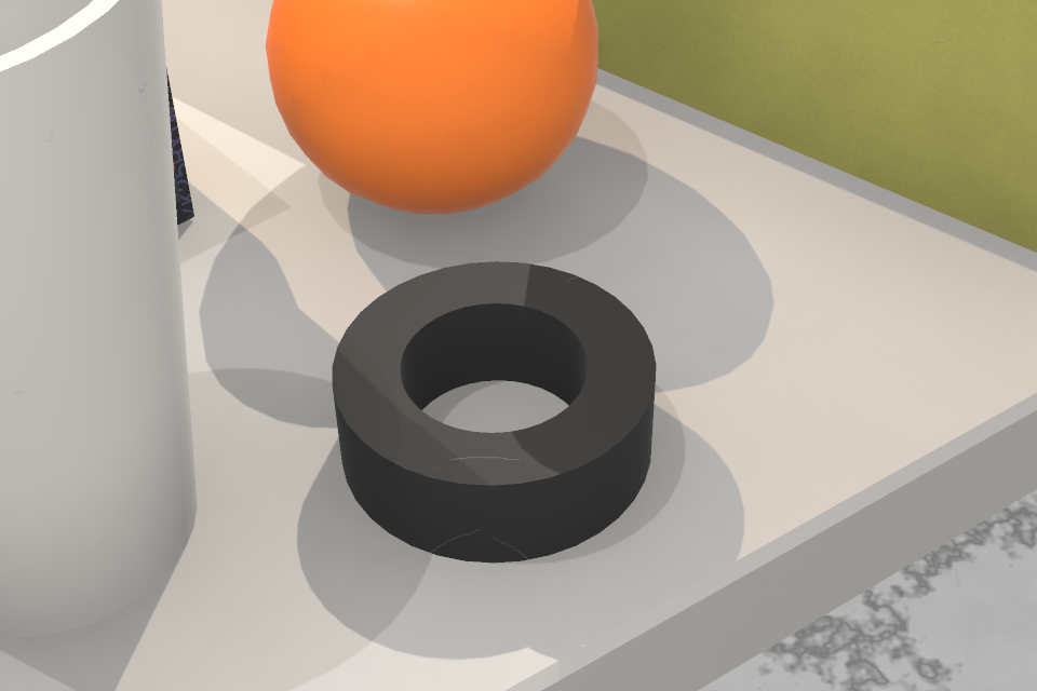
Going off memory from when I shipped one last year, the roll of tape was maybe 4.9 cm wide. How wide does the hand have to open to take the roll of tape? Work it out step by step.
Depth ≈ 27.2 cm
Edges: (336, 411), (652, 411)
Size in pixels = 652 − 336 = 316 px
Focal length ≈ 1640 px
Physical size = depth × size in pixels ÷ focal length = 27.2 × 316 ÷ 1640 = 5.2 cm
